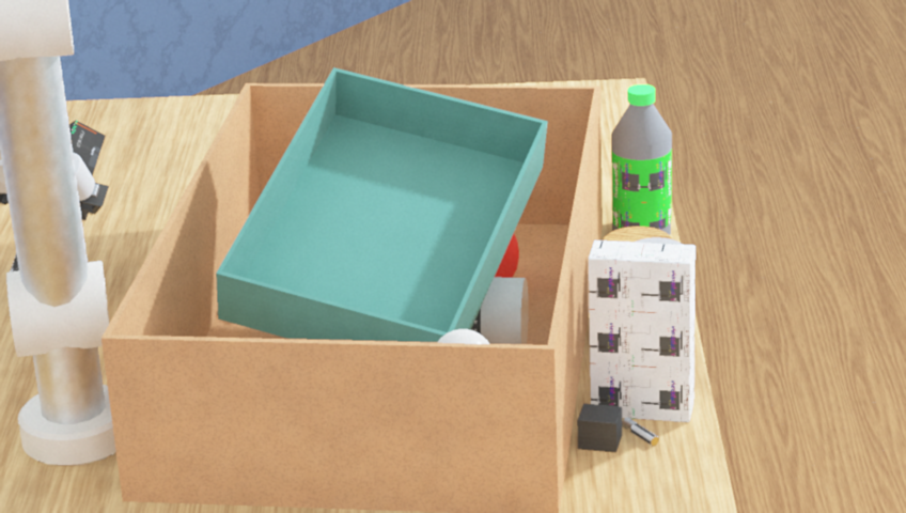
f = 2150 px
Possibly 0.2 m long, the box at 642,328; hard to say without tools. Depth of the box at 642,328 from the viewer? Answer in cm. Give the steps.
Real size ≈ 17.4 cm
Edges: (641, 243), (641, 418)
Size in pixels = 418 - 243 = 175 px
Depth = focal length · real size / size in pixels = 2150 · 17.4 / 175 = 213.8 cm
